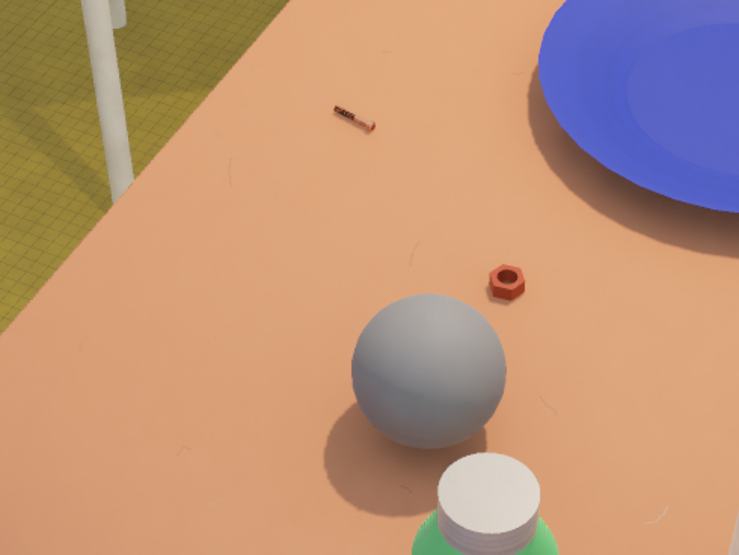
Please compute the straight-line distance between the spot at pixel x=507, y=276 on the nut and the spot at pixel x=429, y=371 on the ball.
About 0.109m.
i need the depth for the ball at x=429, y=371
About 0.634m.
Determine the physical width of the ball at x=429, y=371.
About 0.055m.
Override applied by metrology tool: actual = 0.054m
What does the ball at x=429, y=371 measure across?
0.054m.
